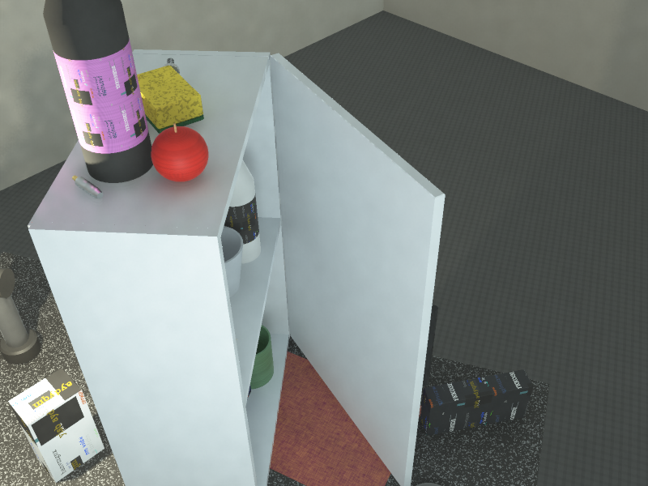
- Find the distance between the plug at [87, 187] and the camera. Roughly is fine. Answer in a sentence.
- Measured from the camera, the plug at [87, 187] is 31 inches away.
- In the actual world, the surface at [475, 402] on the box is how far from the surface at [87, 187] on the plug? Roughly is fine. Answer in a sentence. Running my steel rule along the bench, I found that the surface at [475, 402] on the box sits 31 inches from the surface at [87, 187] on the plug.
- As the crow flies, the surface at [475, 402] on the box to the surface at [87, 187] on the plug is 31 inches.
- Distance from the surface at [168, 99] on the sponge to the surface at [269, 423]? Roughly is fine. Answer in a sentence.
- The straight-line distance between the surface at [168, 99] on the sponge and the surface at [269, 423] is 26 inches.
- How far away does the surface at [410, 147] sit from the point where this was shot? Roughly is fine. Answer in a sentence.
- Seen from the camera, the surface at [410, 147] lies at a depth of 144 inches.
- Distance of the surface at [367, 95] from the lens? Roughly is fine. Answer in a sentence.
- The range from the camera to the surface at [367, 95] is 160 inches.
